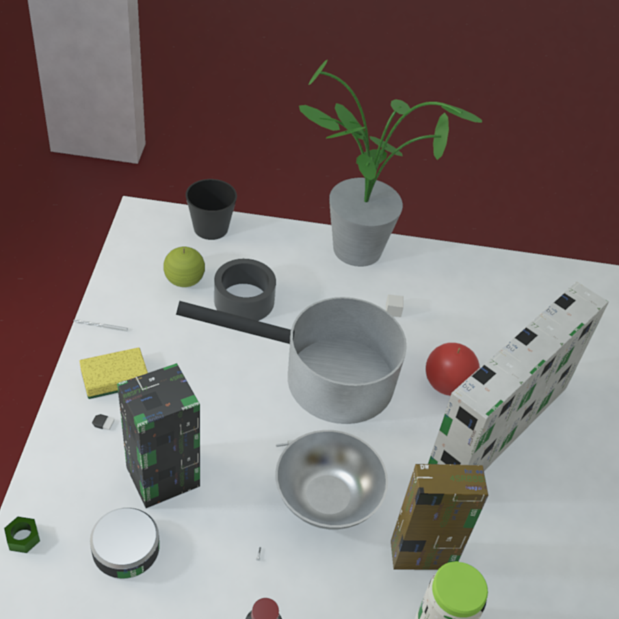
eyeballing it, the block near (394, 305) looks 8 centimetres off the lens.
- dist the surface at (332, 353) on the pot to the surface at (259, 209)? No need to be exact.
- Roughly 137 centimetres
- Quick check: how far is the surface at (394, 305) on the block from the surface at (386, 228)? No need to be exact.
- Roughly 13 centimetres
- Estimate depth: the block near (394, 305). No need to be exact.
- Roughly 144 centimetres
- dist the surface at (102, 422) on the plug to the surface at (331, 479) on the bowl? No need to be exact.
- Roughly 33 centimetres
